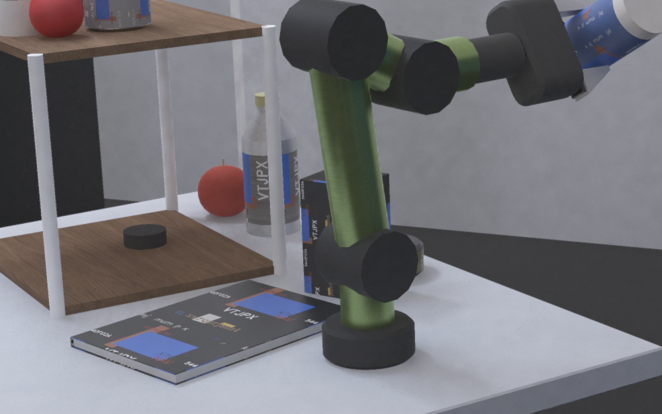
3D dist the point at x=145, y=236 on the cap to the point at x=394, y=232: 0.5m
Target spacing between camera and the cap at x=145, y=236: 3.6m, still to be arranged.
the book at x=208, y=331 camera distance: 1.6m
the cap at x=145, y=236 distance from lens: 1.9m
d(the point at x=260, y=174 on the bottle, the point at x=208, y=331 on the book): 0.4m
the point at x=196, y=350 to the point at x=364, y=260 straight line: 0.2m
